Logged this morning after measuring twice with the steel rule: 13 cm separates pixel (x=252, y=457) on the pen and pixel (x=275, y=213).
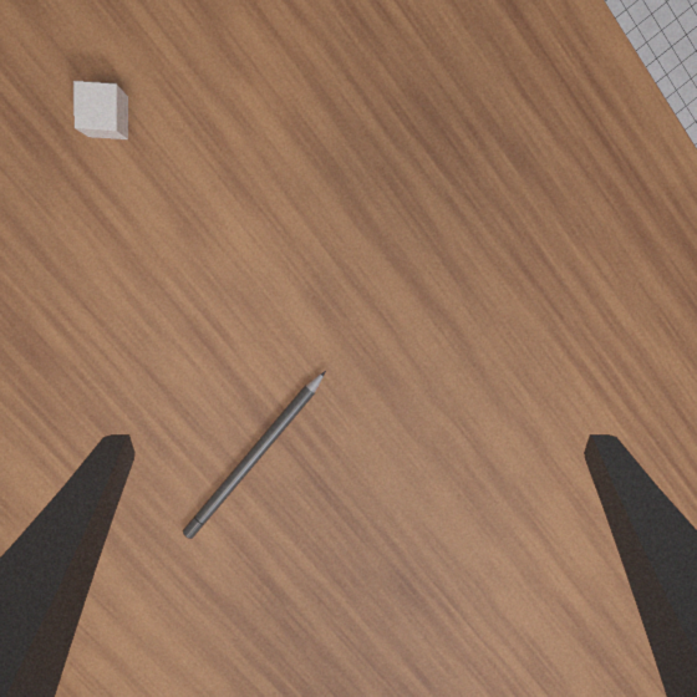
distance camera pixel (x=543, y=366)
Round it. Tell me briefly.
The z-distance from the camera to pixel (x=543, y=366) is 35 cm.
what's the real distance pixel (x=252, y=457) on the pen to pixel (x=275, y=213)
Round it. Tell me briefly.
The Euclidean distance from pixel (x=252, y=457) on the pen to pixel (x=275, y=213) measures 13 cm.
